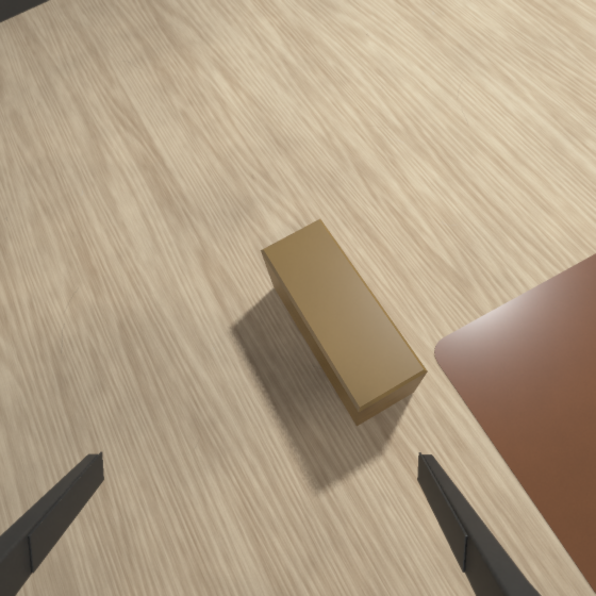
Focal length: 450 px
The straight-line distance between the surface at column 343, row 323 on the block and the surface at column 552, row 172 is 7 inches.
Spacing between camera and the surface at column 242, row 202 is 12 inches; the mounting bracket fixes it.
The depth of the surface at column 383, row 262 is 11 inches.
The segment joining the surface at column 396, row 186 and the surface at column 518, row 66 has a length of 5 inches.
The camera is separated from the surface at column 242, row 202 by 12 inches.
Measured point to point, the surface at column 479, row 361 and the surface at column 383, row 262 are 3 inches apart.
